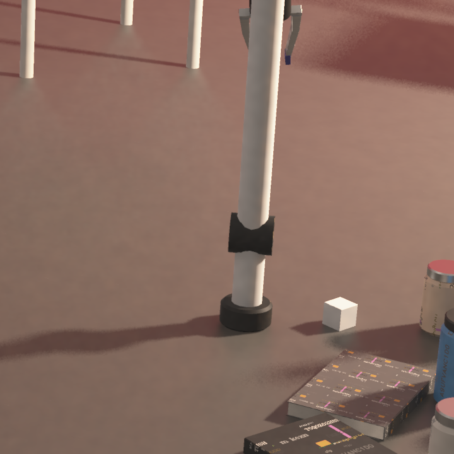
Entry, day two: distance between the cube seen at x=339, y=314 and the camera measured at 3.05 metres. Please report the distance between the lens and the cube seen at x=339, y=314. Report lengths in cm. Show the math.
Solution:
Distance from the camera = 305.0 cm (as stated)
So the depth is 305.0 cm.
